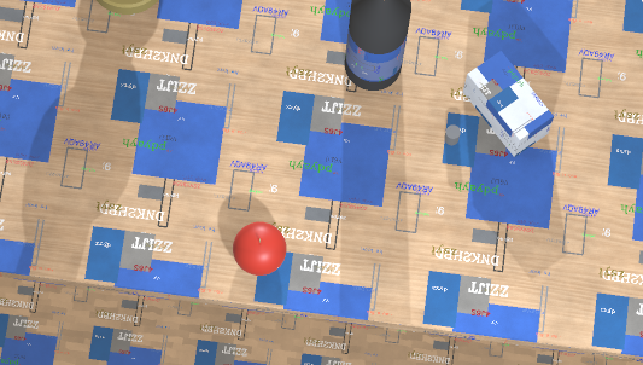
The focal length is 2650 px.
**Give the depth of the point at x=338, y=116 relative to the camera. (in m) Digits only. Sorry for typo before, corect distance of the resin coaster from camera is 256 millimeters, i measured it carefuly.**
4.03

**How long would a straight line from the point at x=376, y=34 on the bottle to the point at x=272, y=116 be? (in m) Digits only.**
0.28

